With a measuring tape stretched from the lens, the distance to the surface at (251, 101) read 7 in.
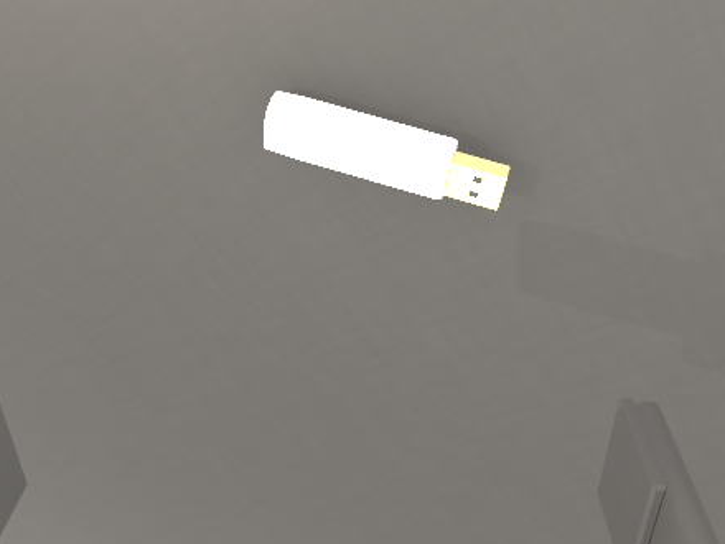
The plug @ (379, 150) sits 6 in from the camera.
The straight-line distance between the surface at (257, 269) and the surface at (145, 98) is 2 in.
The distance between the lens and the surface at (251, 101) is 7 in.
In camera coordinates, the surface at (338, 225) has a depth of 8 in.
